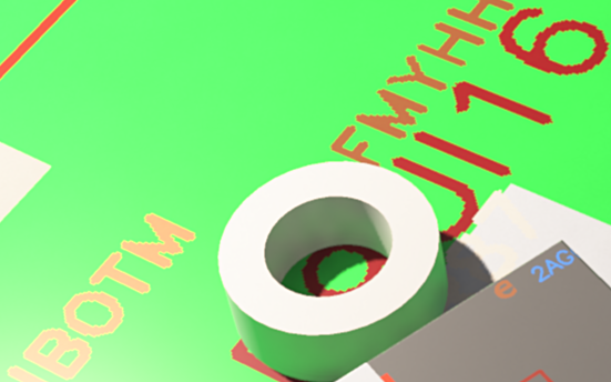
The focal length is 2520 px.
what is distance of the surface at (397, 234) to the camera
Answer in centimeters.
61.5

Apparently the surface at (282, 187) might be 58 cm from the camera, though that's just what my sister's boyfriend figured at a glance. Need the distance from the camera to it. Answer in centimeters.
63.1

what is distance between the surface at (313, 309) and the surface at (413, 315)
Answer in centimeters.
2.4

